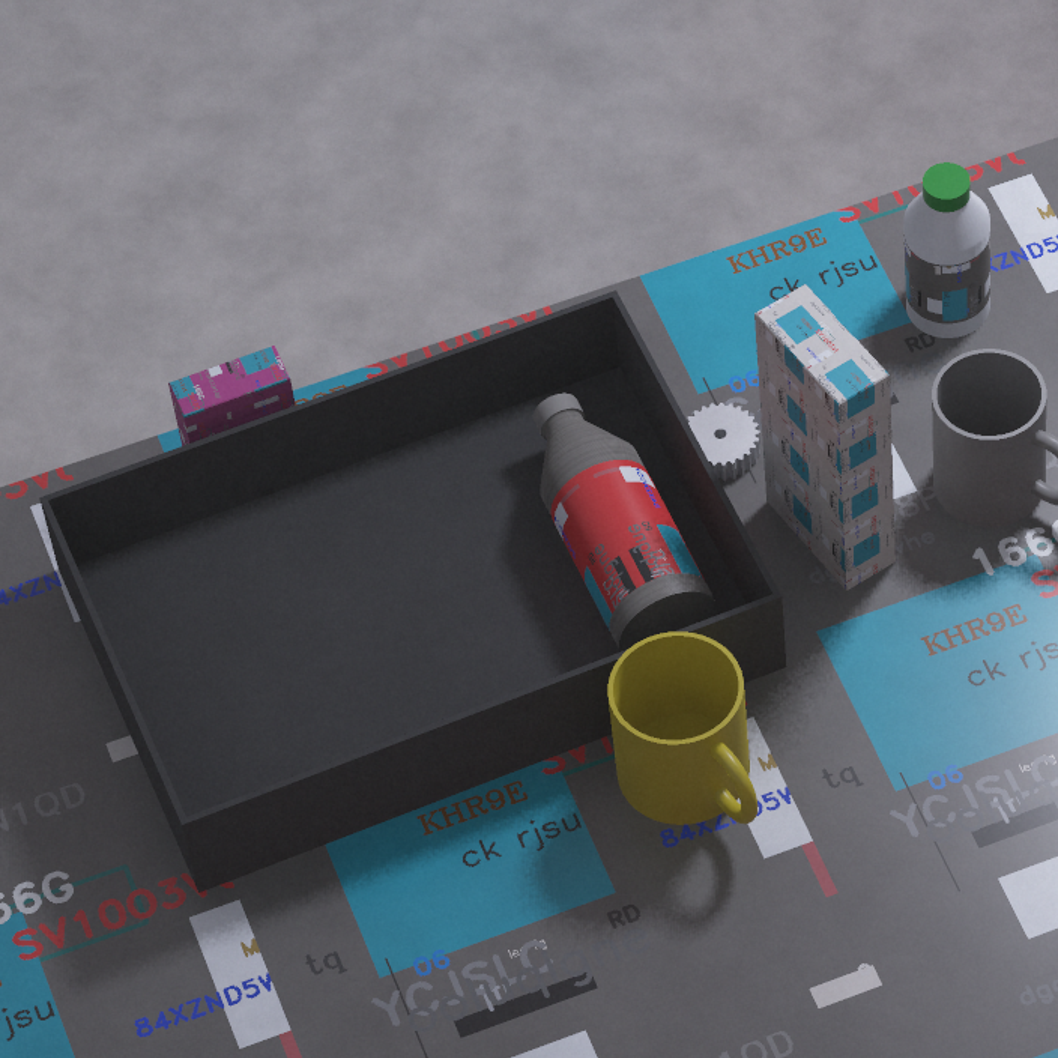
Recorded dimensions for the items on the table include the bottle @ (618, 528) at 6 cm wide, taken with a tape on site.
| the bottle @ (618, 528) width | 6 cm |
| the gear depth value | 288 cm |
